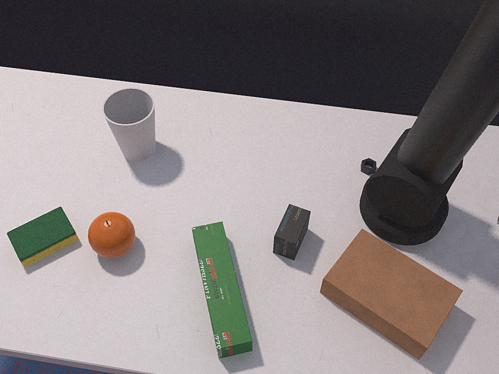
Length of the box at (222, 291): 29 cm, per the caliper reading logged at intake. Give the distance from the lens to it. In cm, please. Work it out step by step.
Actual size = 29.0 cm (from the question)
Endpoints: (208, 223), (236, 354)
Apparent size = sqrt((236 - 208)**2 + (354 - 223)**2) = 134 px
Focal length ~ 560 px
Distance = focal length * actual size / apparent size = 560 * 29.0 / 134 = 121.2 cm
